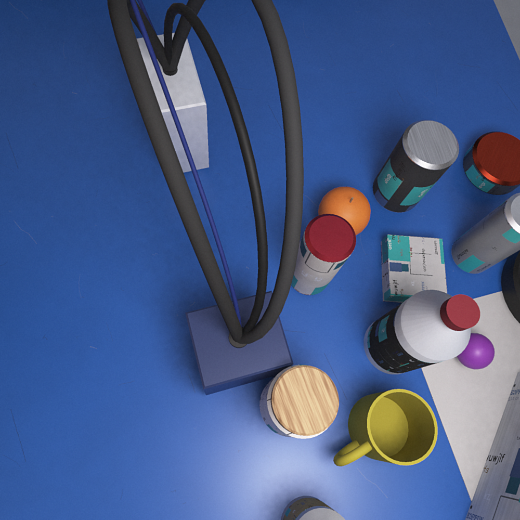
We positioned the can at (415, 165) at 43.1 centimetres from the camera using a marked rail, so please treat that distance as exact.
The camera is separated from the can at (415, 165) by 43.1 centimetres.
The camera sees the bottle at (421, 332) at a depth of 35.4 centimetres.
